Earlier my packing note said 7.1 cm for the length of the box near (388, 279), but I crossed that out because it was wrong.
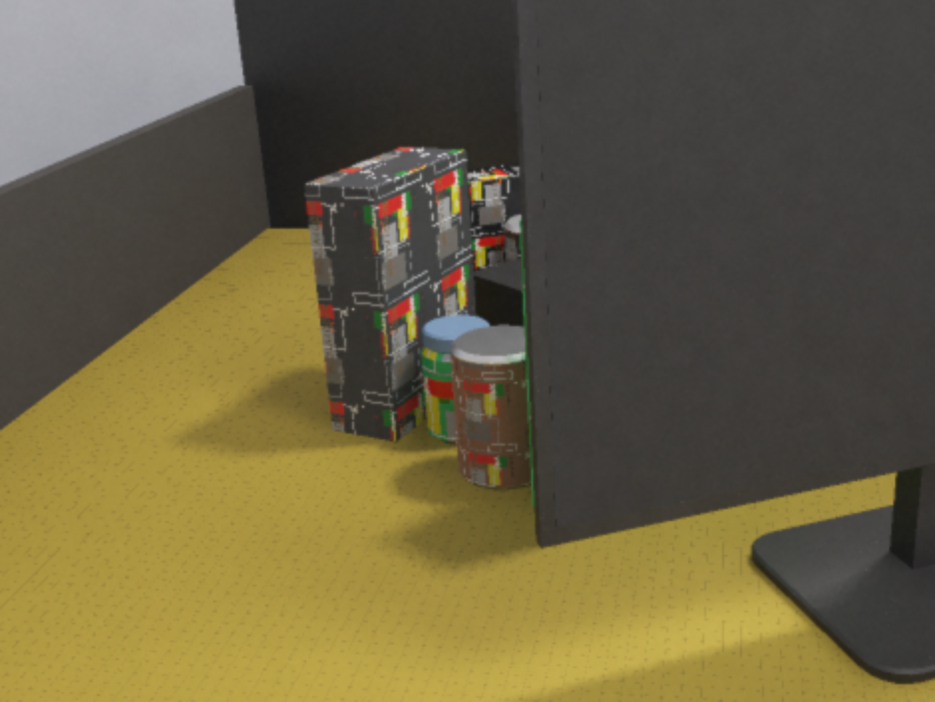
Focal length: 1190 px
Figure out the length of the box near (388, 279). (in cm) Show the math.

Distance ≈ 100.5 cm
Edges: (384, 153), (402, 436)
Span in the image = √((402 - 384)² + (436 - 153)²) = 284 px
Physical span = distance · span in the image / focal length = 100.5 · 284 / 1190 = 24.0 cm
